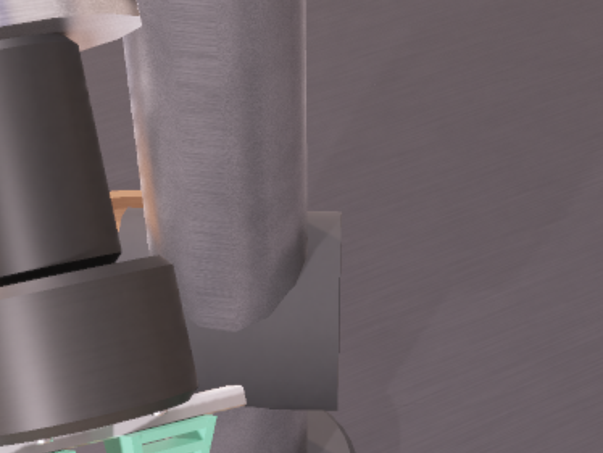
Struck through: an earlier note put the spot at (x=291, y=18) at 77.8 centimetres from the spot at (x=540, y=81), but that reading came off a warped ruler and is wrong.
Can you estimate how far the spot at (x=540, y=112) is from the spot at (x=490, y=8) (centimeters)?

15.6

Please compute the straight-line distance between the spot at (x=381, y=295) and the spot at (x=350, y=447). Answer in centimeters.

17.9

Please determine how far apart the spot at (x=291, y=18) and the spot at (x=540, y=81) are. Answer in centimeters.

66.3

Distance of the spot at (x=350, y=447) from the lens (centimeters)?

97.2

